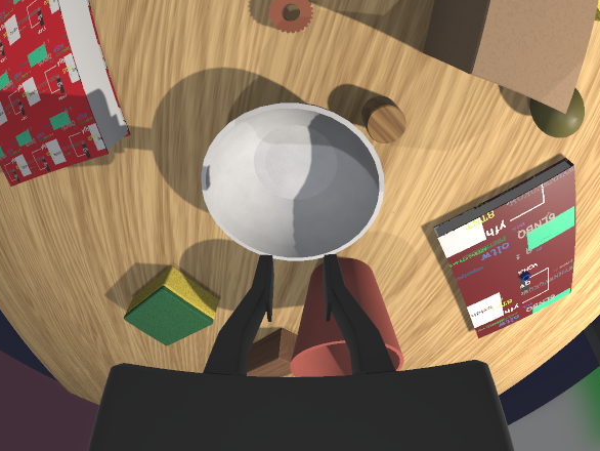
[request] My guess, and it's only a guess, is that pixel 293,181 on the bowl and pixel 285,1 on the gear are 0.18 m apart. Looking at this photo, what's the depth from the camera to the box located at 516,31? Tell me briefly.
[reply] 0.094 m or so.
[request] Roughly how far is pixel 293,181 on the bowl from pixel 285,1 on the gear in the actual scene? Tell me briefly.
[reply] The distance is about 0.125 m.
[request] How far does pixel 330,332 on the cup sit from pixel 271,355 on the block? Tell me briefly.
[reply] I get 0.153 m.
